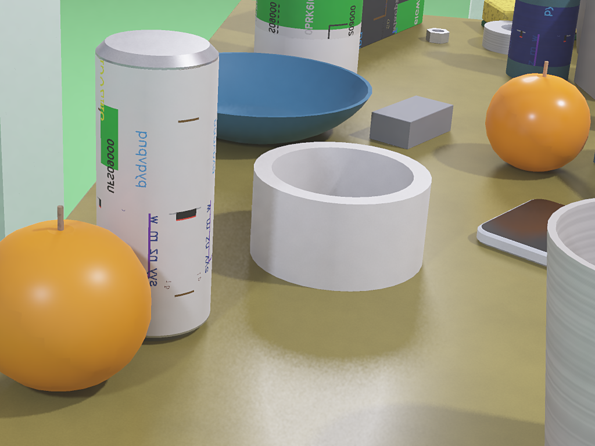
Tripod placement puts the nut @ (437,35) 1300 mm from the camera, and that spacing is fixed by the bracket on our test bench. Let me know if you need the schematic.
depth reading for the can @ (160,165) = 580 mm.
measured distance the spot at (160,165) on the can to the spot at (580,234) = 210 mm.
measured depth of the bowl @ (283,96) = 1033 mm.
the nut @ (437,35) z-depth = 1300 mm.
